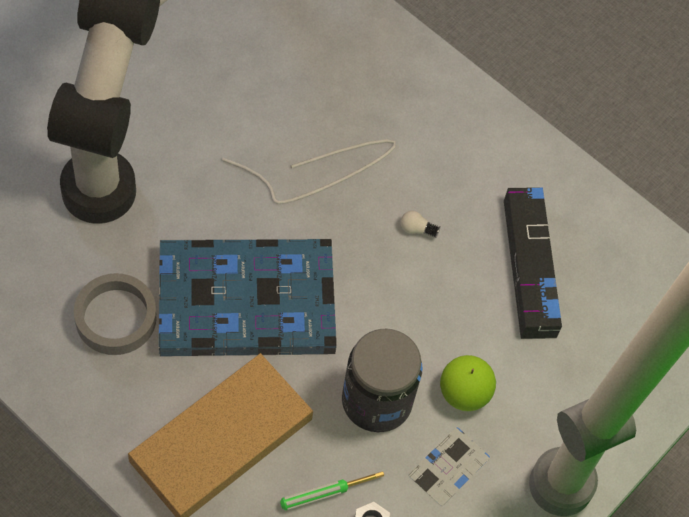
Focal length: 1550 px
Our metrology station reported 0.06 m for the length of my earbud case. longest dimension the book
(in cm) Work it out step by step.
Distance ≈ 186.1 cm
Opposite edges: (160, 298), (334, 296)
Apparent size = √((334 - 160)² + (298 - 296)²) = 174 px
Physical size = distance · apparent size / focal length = 186.1 · 174 / 1550 = 20.9 cm
